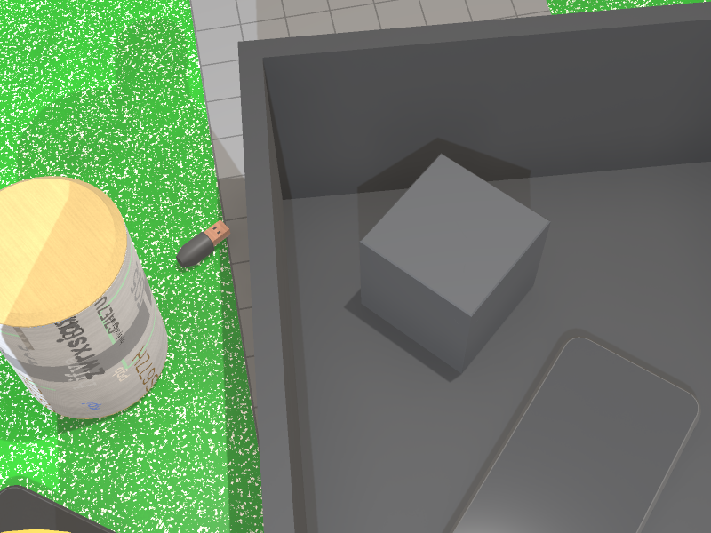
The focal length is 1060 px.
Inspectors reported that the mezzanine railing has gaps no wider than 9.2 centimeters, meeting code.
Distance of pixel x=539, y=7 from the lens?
Roughly 64.9 centimeters
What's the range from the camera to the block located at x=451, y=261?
Roughly 48.4 centimeters
